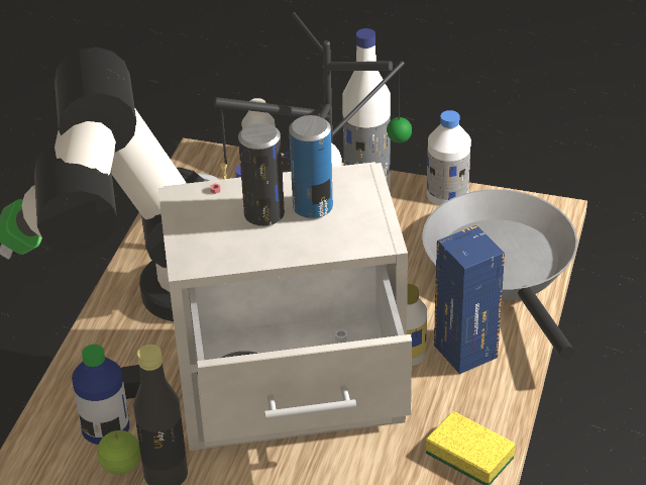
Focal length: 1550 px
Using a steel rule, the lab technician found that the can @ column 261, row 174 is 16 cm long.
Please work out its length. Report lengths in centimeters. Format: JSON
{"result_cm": 16}

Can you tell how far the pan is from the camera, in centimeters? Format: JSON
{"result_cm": 283}

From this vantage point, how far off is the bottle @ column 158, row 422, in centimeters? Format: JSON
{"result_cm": 231}

